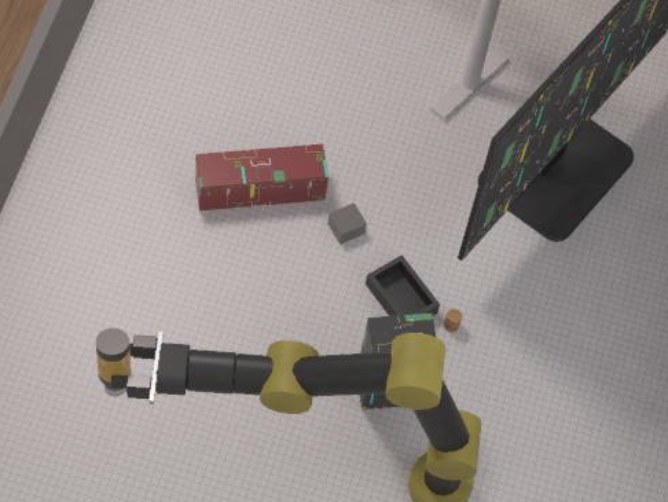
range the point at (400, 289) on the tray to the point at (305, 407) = 1.4 ft
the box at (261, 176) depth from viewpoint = 9.5 ft
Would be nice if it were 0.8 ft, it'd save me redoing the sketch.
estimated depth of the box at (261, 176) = 9.5 ft
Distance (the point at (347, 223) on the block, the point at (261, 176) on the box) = 0.5 ft
